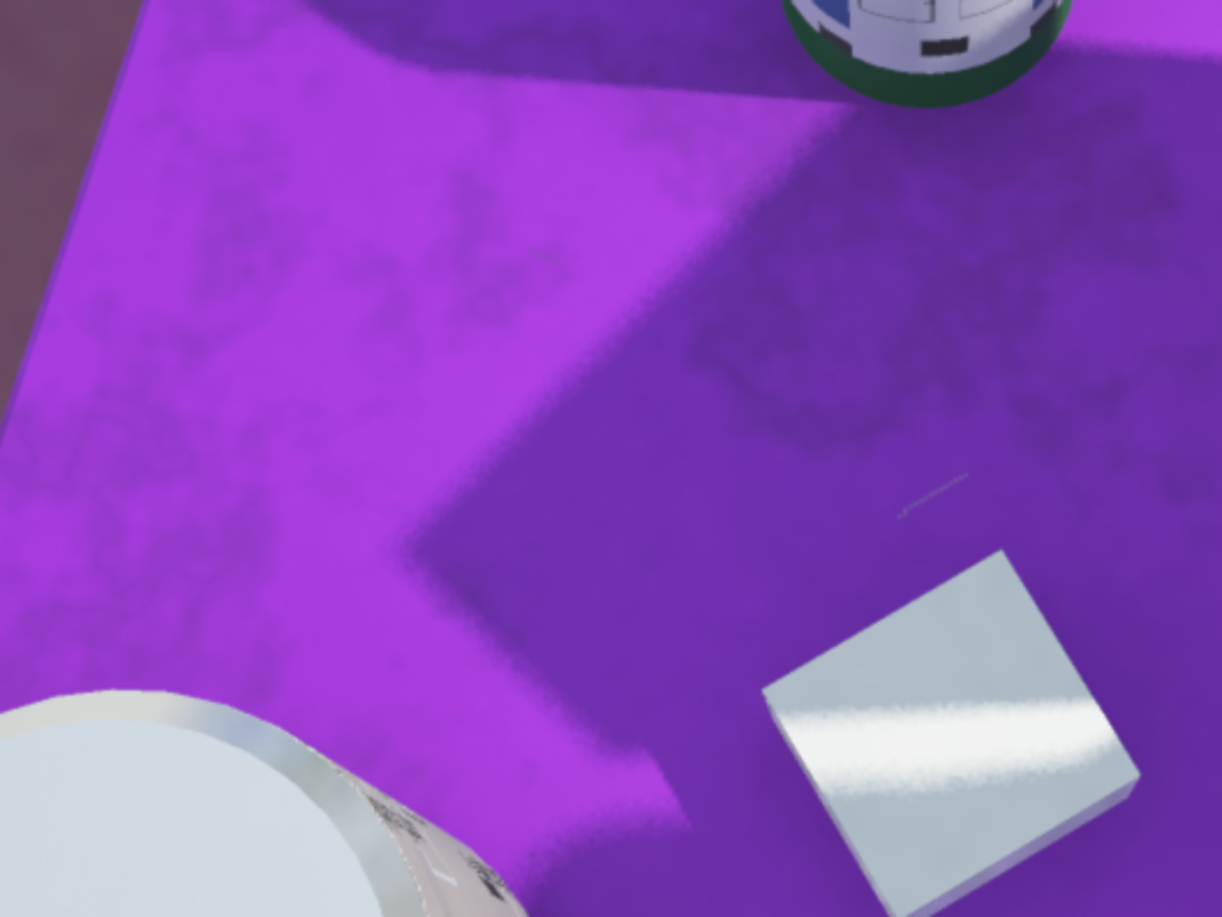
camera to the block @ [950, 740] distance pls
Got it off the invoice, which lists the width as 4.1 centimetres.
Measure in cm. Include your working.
Physical size ~ 4.1 cm (from the question)
Edge pixels: (830, 812), (1074, 666)
Apparent size = sqrt((1074 - 830)**2 + (812 - 666)**2) = 284 px
Focal length ~ 2690 px
Depth = focal length * physical size / apparent size = 2690 * 4.1 / 284 = 38.8 cm
